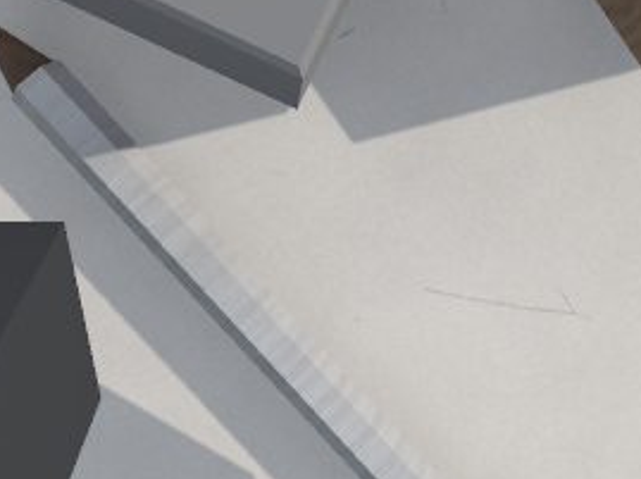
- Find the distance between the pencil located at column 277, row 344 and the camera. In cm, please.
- 13.5 cm.
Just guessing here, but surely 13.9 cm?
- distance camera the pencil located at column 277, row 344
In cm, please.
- 13.5 cm.
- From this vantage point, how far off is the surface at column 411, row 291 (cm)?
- 14.3 cm.
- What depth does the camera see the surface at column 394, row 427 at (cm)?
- 14 cm.
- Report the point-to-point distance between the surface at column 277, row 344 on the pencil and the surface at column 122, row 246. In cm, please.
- 2.6 cm.
